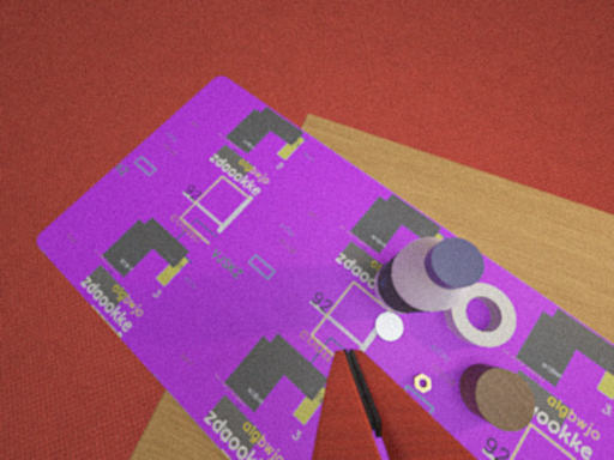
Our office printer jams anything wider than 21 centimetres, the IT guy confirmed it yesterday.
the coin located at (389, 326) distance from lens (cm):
27.7
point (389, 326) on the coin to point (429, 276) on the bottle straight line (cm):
11.9
